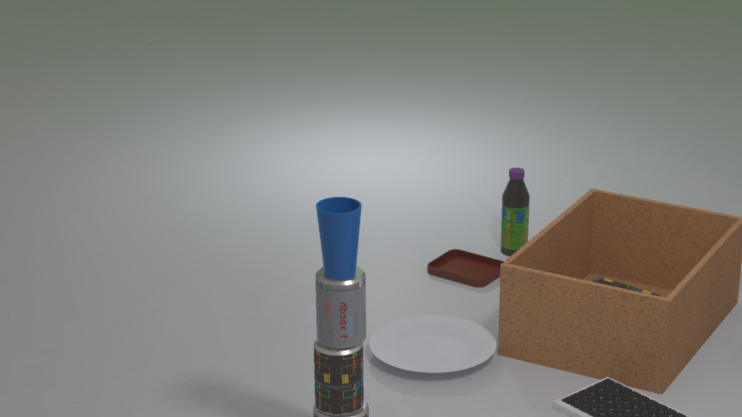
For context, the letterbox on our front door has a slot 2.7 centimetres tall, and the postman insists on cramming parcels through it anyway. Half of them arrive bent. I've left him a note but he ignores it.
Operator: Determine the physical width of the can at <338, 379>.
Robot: 7 centimetres.
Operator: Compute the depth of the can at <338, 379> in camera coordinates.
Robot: 241 centimetres.
